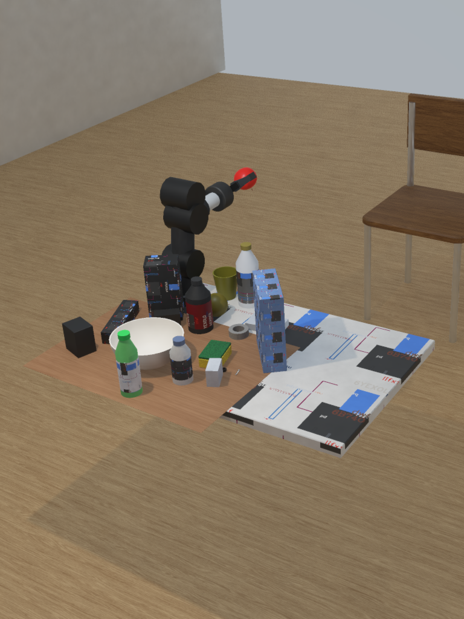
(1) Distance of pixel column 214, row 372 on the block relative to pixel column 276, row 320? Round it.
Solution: My estimate is 0.2 meters.
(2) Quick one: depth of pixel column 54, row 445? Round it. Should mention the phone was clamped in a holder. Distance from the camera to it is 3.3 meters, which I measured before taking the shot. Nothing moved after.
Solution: It's 3.3 meters away.
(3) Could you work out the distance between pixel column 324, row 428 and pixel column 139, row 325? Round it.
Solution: I get 0.6 meters.
